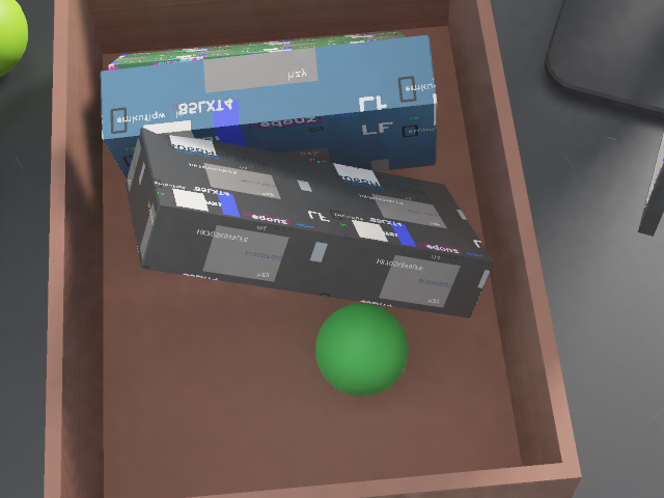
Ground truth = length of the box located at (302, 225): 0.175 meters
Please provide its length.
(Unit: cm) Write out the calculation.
Physical size = 17.5 cm, as given
There's nothing to calculate: the length is 17.5 cm.
